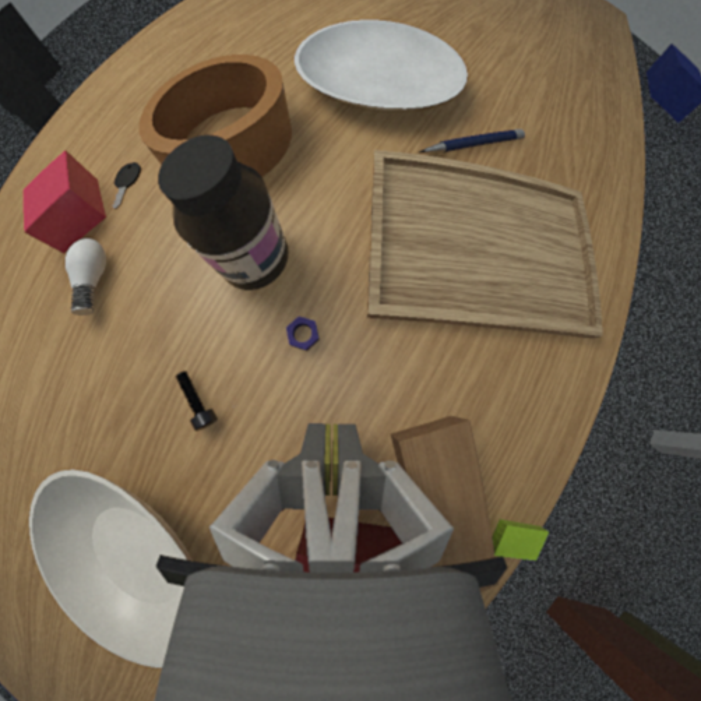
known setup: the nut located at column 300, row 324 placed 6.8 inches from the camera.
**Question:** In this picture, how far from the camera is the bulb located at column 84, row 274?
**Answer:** 6.1 inches

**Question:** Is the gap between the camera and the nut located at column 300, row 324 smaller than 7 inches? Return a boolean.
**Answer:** true

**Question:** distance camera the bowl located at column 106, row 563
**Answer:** 6 inches

